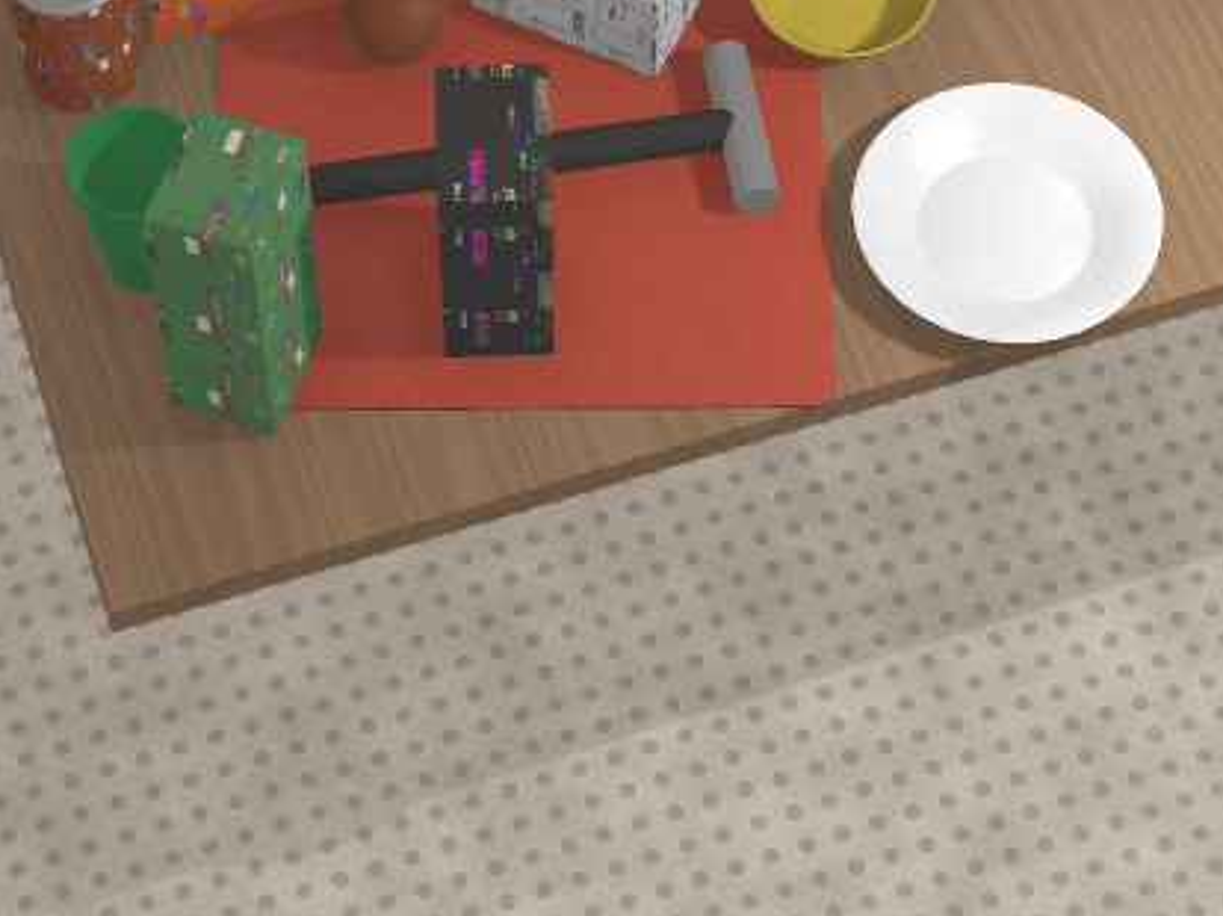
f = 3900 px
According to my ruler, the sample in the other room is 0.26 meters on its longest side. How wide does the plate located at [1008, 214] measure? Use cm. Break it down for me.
Depth ~ 232.0 cm
Edges: (855, 212), (1159, 212)
Size in pixels = 1159 - 855 = 304 px
Actual size = depth * size in pixels / focal length = 232.0 * 304 / 3900 = 18.1 cm
